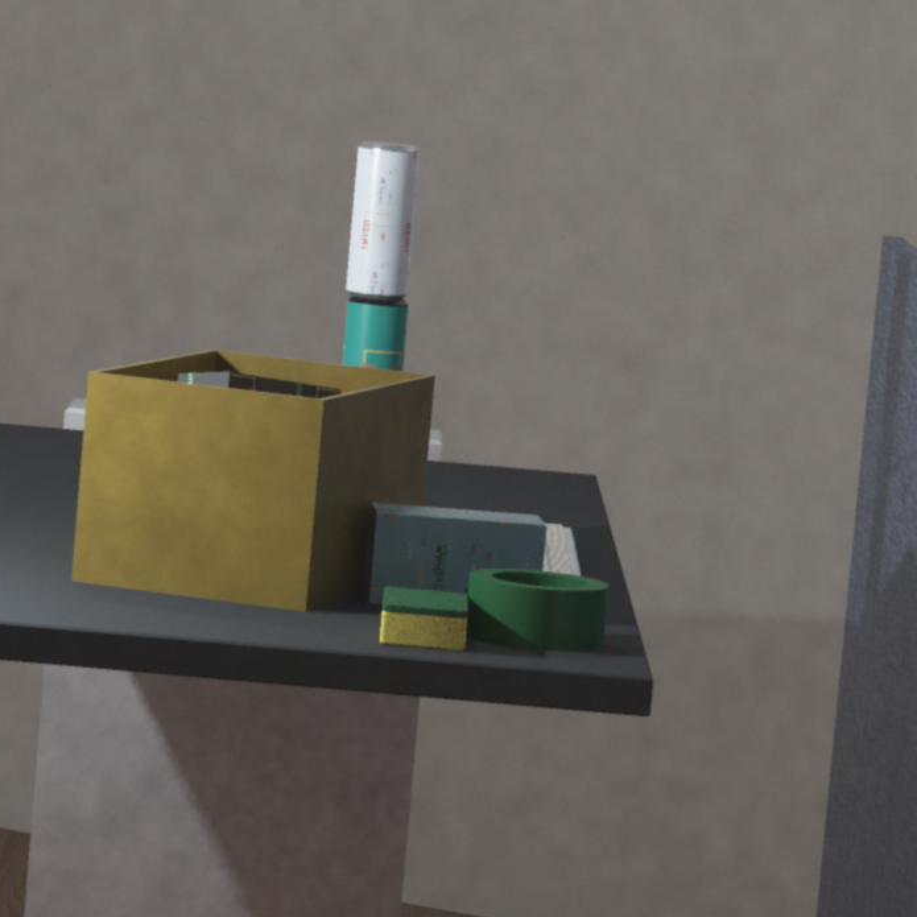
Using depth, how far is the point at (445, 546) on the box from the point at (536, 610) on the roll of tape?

0.2 m

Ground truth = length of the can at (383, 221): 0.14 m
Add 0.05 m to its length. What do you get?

0.19 m

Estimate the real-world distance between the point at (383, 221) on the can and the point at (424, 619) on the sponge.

0.64 m

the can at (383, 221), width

0.05 m

